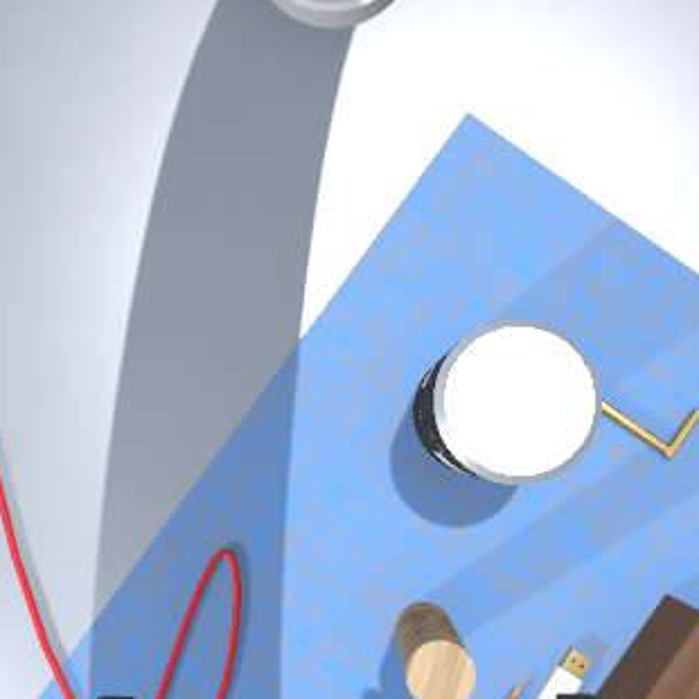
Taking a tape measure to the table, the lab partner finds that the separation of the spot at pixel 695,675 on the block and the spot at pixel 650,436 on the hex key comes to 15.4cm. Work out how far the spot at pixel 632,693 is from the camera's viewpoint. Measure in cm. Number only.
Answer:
49.4
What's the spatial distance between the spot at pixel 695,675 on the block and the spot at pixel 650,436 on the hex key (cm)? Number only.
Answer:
15.4
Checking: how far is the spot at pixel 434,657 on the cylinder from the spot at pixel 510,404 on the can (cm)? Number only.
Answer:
14.8
